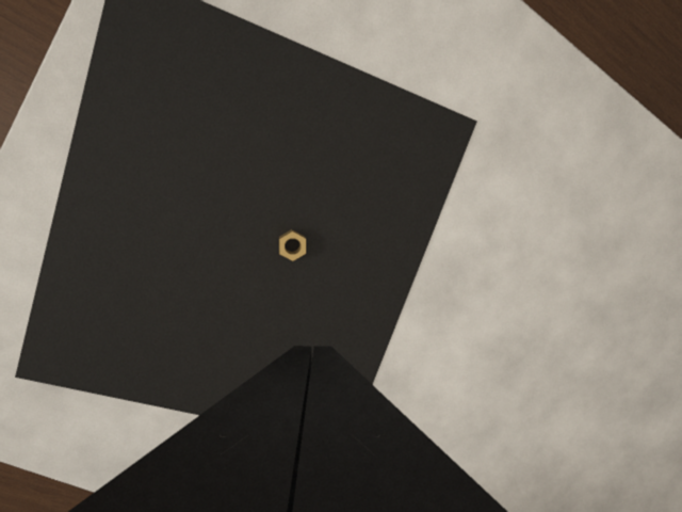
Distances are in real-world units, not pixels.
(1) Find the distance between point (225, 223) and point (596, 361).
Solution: 35.9 cm.
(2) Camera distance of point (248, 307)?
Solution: 32.5 cm.
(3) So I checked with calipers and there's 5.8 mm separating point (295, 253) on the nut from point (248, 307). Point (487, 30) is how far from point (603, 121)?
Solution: 12.4 cm.
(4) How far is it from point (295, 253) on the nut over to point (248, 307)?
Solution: Roughly 5.8 cm. The 5.8 mm figure must have the wrong number or unit.
